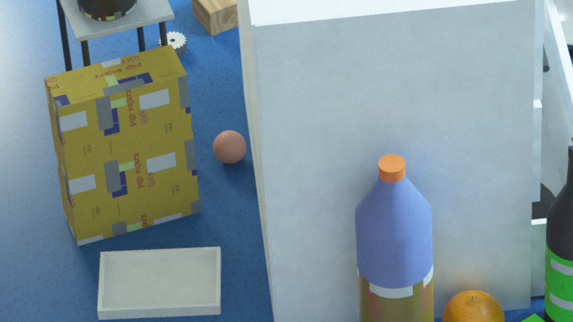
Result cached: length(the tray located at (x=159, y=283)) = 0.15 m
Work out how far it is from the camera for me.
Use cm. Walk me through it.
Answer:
Physical size = 15.0 cm, as given
Edges: (98, 285), (220, 280)
Size in the image = sqrt((220 - 98)^2 + (285 - 280)^2) = 122 px
Focal length ≈ 2700 px
Distance = focal length * physical size / size in the image = 2700 * 15.0 / 122 = 332.0 cm
